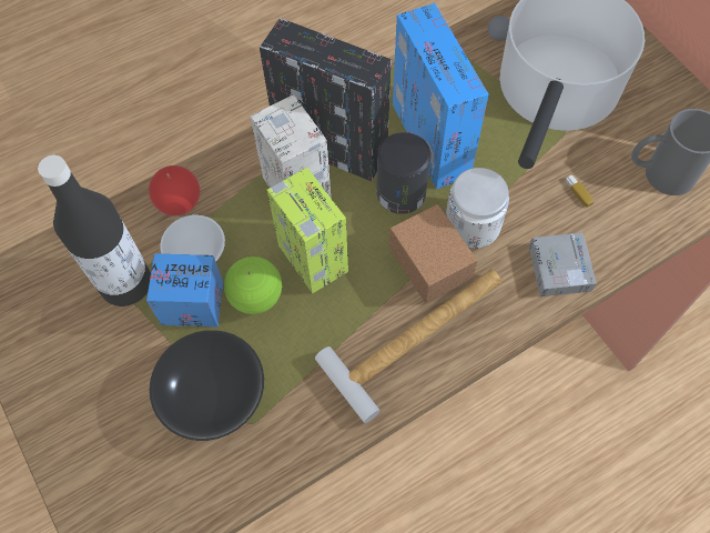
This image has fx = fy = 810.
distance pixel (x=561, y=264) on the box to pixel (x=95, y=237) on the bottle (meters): 0.62
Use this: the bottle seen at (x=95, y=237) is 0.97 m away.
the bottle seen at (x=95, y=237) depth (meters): 0.97
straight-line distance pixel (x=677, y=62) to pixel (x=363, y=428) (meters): 0.79
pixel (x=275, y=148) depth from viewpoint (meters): 1.06
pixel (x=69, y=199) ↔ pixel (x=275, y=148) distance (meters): 0.28
